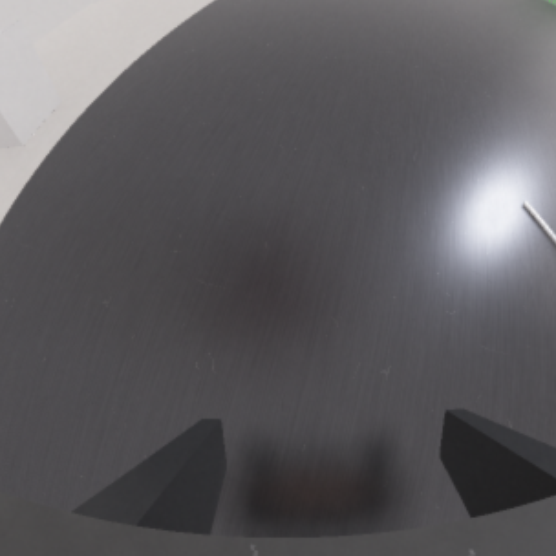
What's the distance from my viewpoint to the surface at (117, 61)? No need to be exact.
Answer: 208 cm
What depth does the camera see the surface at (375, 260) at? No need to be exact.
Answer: 18 cm
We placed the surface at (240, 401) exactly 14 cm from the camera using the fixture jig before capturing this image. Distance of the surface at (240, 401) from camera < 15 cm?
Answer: Yes
